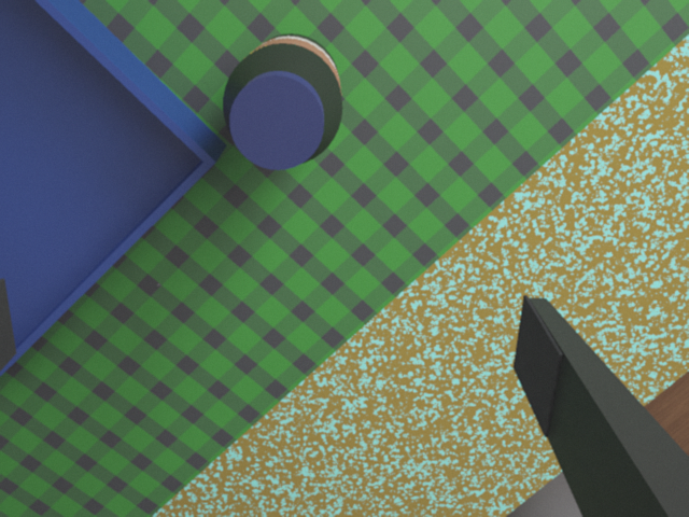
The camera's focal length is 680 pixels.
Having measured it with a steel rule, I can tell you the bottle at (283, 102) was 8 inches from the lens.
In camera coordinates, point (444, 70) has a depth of 12 inches.
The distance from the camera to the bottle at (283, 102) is 8 inches.
